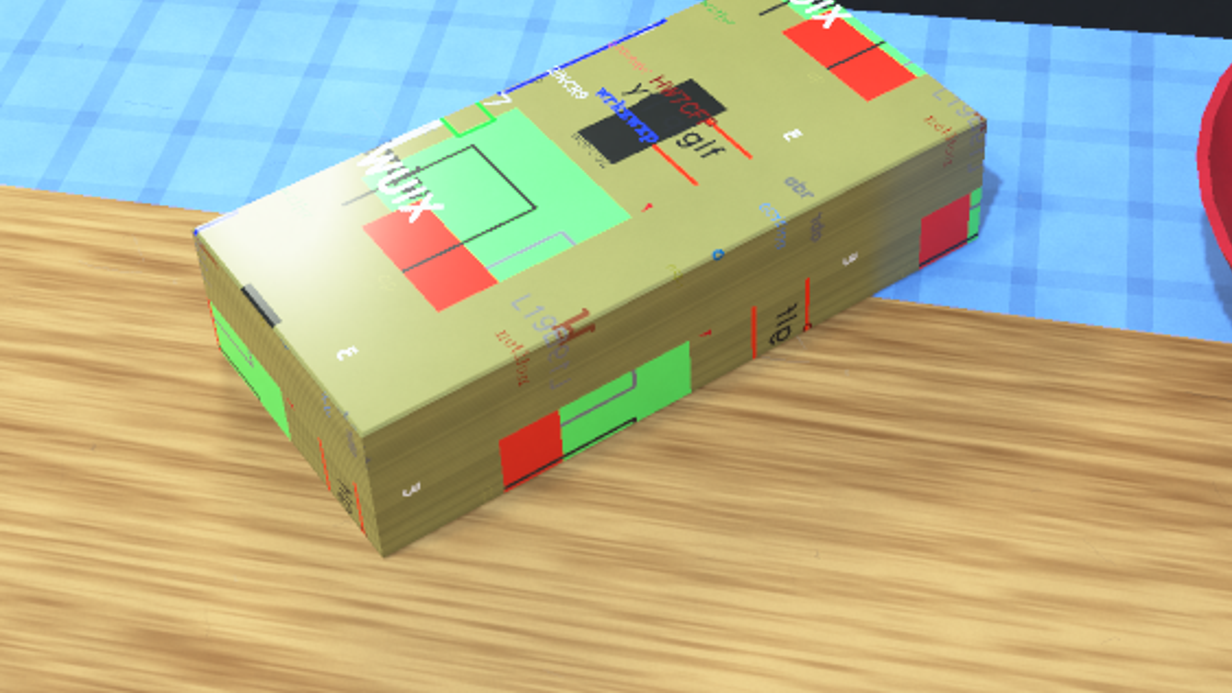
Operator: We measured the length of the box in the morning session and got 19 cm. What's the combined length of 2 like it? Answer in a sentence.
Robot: That would be 38 cm.
